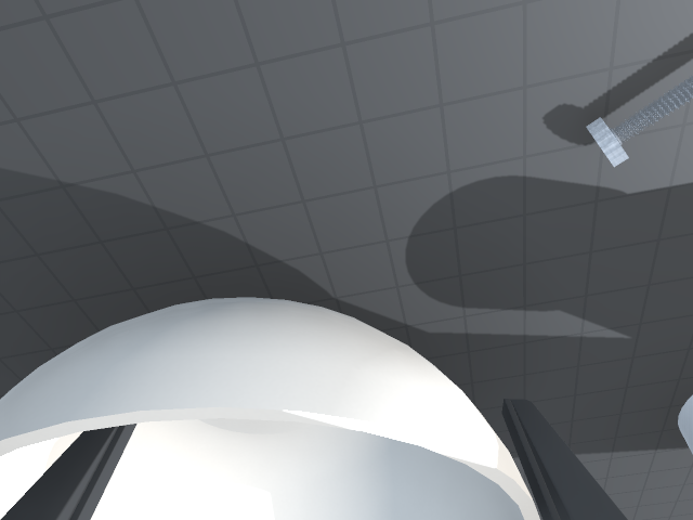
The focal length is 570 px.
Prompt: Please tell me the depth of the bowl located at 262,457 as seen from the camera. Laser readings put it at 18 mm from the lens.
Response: Roughly 18.4 centimetres. The 18 mm figure must have the wrong number or unit.

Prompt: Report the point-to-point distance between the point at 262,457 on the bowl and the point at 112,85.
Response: About 12.7 centimetres, straight-line.

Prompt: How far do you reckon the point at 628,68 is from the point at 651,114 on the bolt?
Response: That's roughly 0.9 centimetres.

